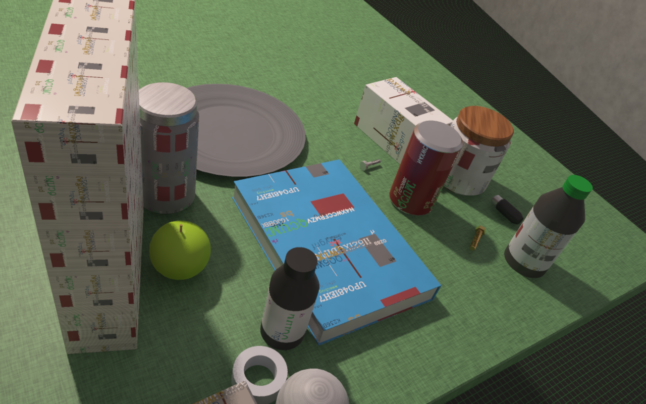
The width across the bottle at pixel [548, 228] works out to 58 millimetres.
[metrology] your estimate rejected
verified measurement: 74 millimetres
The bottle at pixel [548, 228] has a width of 74 millimetres.
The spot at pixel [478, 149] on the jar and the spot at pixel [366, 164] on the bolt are 205 millimetres apart.
